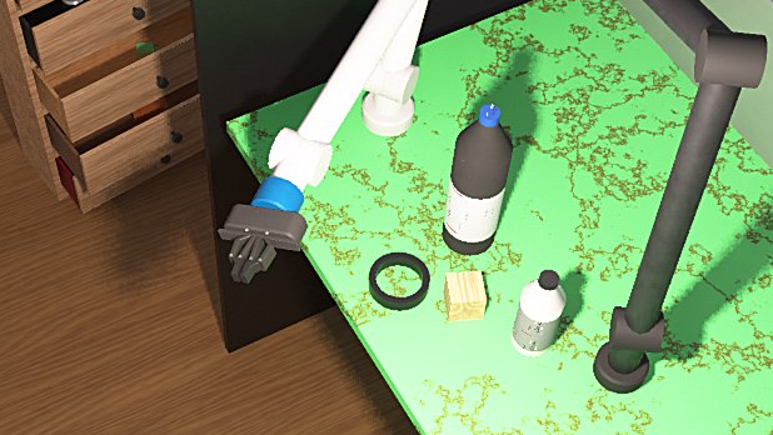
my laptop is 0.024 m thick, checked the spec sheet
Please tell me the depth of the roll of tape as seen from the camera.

2.07 m

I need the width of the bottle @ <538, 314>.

0.06 m

